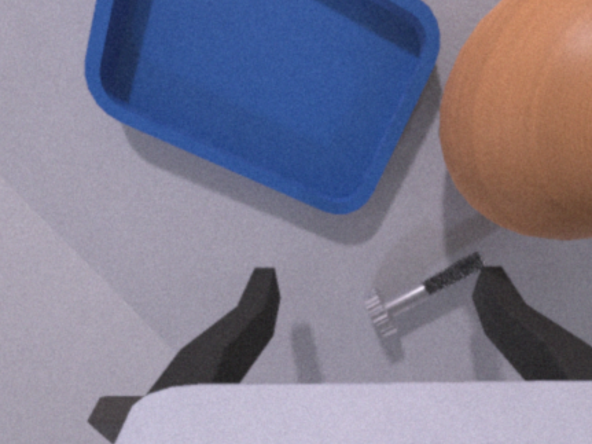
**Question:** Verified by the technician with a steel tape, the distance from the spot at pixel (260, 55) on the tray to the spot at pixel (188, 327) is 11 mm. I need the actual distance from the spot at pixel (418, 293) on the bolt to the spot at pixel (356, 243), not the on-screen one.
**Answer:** 3cm

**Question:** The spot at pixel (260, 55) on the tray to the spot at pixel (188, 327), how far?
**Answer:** That 11 mm doesn't fit this picture. I'd estimate 11cm.

